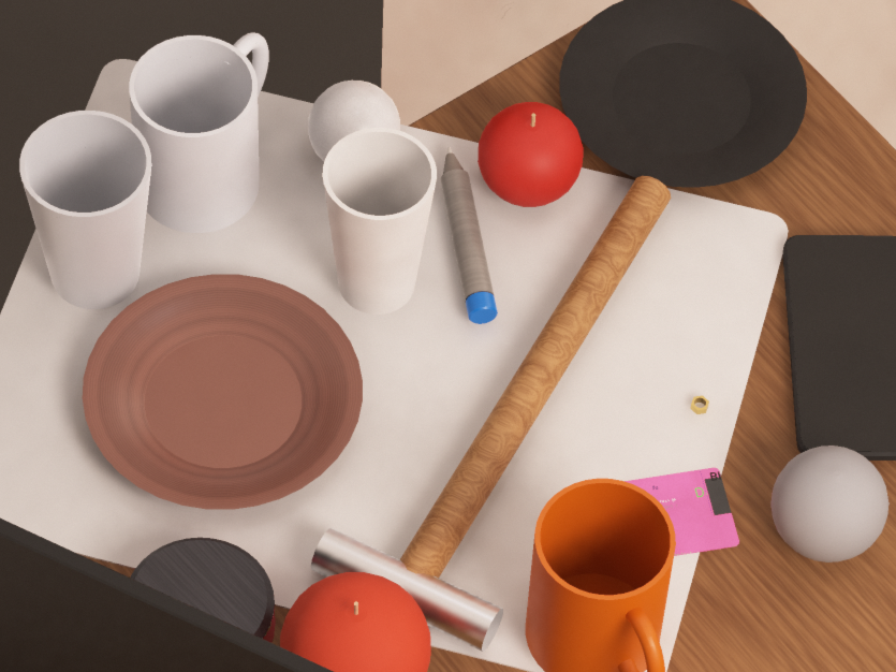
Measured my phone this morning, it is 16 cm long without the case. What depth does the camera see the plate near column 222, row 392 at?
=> 214 cm
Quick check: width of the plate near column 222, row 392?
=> 16 cm
